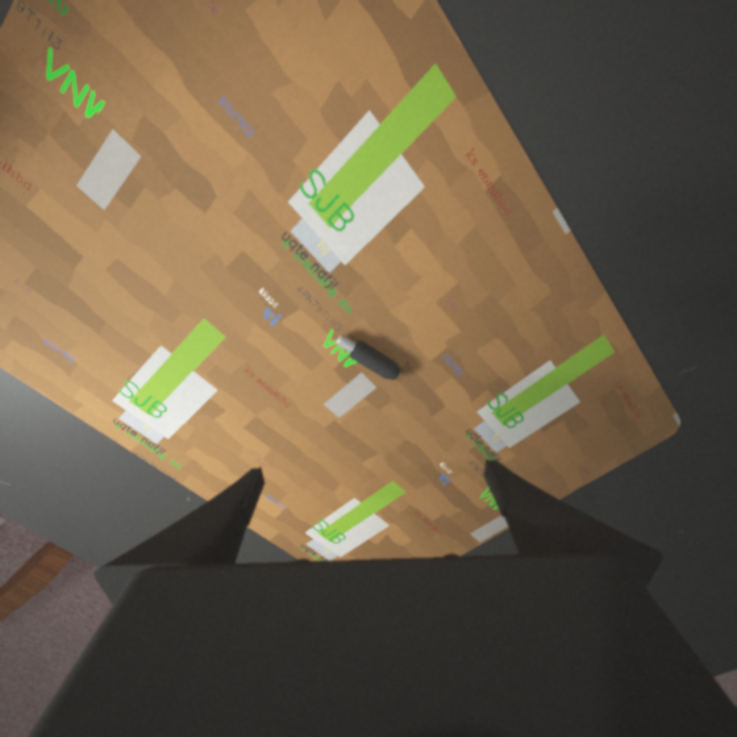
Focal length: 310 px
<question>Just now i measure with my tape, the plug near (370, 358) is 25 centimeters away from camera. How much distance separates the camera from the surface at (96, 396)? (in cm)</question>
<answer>Roughly 28 centimeters</answer>
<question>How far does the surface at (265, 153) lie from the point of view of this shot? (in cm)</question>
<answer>Roughly 21 centimeters</answer>
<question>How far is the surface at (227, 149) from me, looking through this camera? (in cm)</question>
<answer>Roughly 21 centimeters</answer>
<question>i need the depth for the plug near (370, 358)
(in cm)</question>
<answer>25 centimeters</answer>
